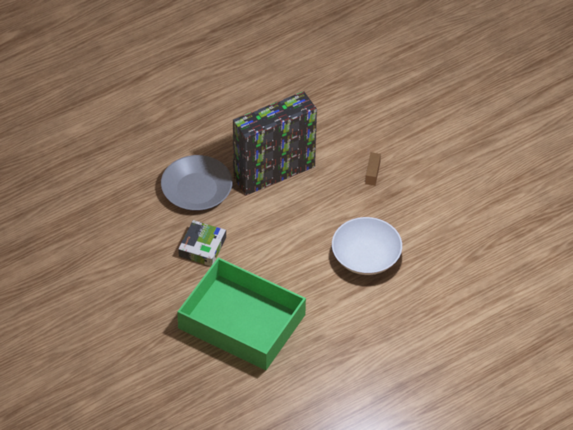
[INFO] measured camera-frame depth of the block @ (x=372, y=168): 5 m.
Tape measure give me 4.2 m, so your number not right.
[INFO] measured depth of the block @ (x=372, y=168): 4.2 m.
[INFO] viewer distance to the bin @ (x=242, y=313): 4 m.
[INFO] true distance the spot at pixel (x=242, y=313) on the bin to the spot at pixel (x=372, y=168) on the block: 0.4 m.
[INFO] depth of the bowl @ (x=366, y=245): 4.1 m.
